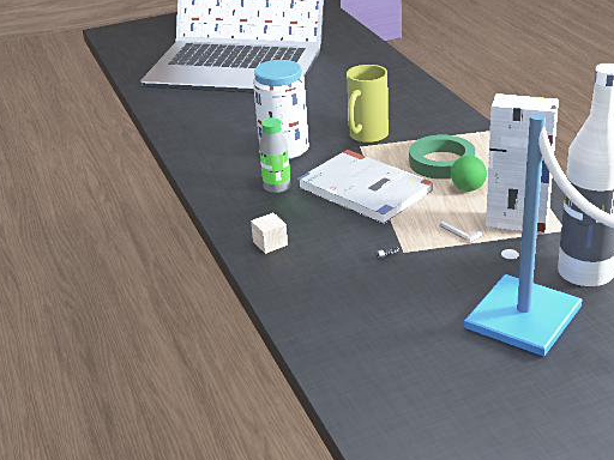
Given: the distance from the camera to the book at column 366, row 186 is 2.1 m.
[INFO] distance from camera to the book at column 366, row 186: 2.1 m
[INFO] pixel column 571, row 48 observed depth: 5.4 m
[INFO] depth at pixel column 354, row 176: 2.1 m
